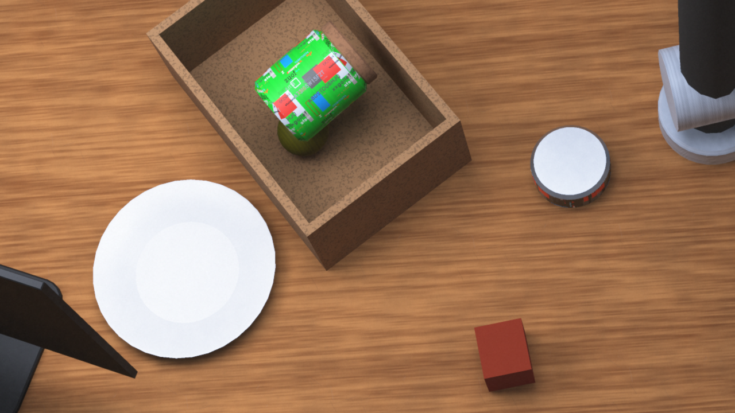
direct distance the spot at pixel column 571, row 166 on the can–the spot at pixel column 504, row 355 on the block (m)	0.22
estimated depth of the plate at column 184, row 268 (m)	2.19
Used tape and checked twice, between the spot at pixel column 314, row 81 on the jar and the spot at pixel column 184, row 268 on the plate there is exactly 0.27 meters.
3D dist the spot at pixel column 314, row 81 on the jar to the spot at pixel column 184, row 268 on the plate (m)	0.27
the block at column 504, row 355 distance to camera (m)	2.06
